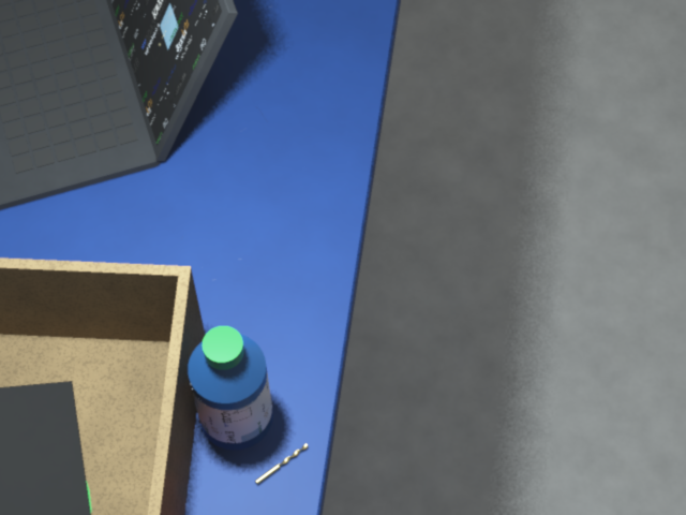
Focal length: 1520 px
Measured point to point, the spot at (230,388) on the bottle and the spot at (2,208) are 0.325 m apart.
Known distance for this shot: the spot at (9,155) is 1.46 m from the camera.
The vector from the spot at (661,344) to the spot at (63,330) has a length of 1.287 m.
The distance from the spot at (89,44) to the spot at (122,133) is 0.116 m.
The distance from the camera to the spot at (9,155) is 1.46 m.
